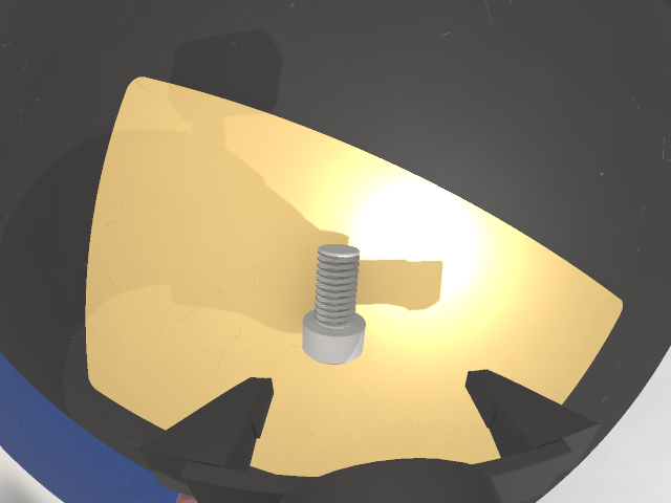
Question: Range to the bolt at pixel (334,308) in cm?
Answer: 13.6 cm

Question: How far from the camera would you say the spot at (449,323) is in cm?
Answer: 16.4 cm

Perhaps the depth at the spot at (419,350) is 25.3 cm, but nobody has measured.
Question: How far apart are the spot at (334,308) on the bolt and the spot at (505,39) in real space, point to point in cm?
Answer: 17.5 cm

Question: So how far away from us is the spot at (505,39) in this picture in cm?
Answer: 12.4 cm

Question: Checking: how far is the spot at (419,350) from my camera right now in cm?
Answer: 16.9 cm

